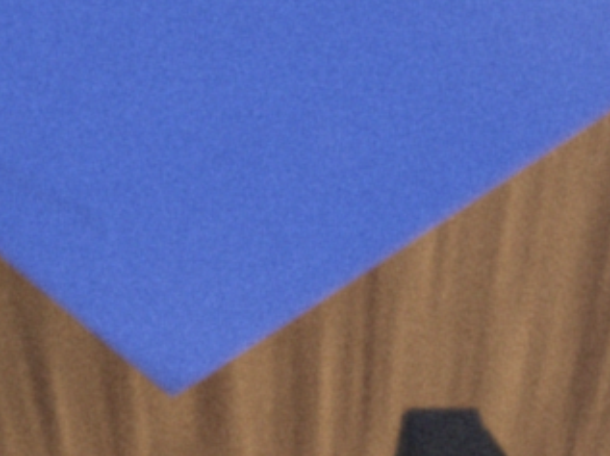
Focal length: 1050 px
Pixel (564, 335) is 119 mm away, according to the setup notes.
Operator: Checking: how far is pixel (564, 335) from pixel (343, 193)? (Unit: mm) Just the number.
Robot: 75
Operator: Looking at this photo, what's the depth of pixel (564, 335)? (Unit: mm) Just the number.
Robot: 119
